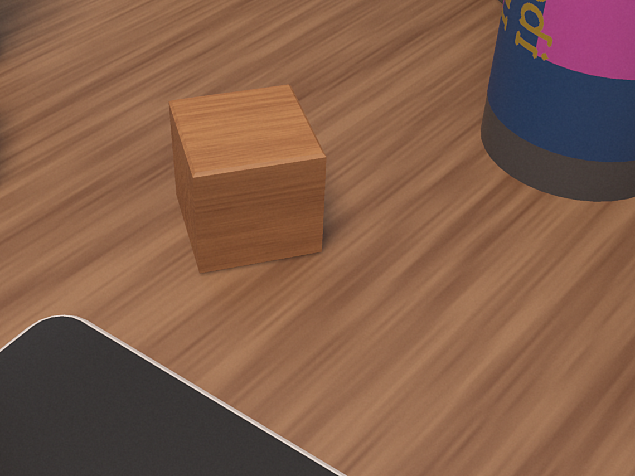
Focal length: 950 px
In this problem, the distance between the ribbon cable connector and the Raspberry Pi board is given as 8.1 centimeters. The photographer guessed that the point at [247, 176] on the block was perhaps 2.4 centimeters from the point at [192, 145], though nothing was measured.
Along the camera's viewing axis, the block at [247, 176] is 24 centimeters out.
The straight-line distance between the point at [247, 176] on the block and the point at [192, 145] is 1.7 centimeters.
